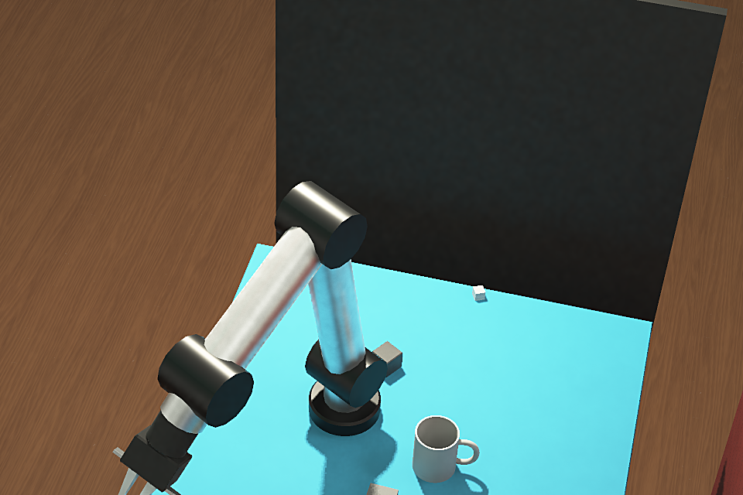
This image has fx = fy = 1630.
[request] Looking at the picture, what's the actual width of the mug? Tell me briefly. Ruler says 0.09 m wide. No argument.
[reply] 0.09 m
